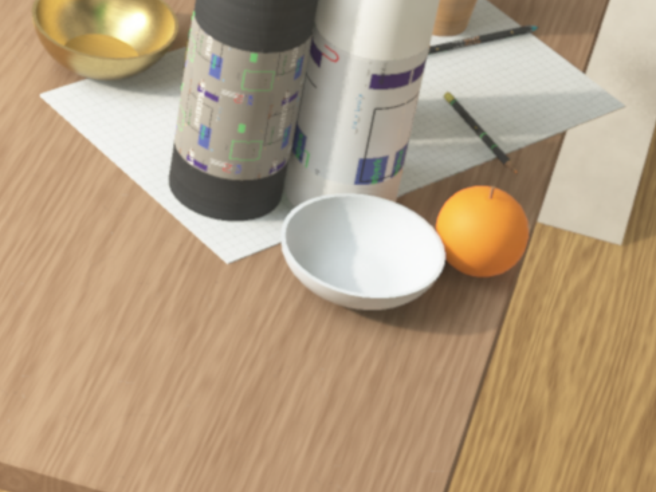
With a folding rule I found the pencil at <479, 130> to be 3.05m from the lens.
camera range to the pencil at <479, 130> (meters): 3.05
